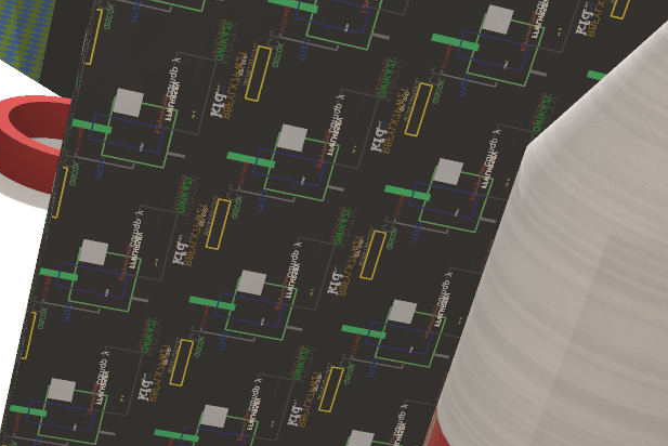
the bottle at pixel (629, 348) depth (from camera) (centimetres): 36
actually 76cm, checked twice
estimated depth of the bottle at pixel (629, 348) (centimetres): 76
